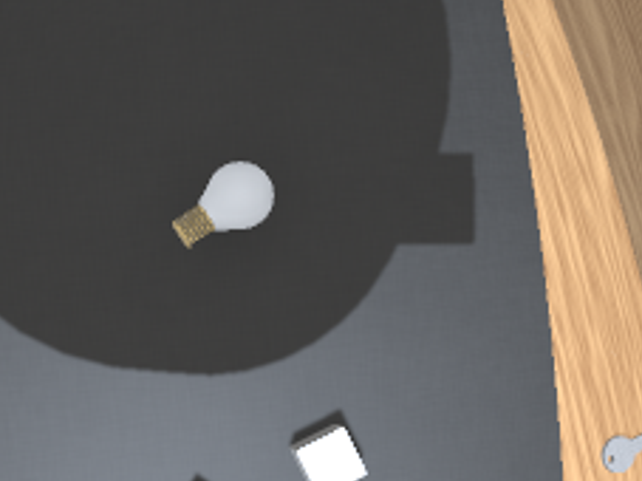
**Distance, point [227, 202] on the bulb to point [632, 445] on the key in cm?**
23

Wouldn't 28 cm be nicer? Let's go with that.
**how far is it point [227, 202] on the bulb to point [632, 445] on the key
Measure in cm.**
23

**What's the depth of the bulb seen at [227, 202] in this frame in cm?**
33

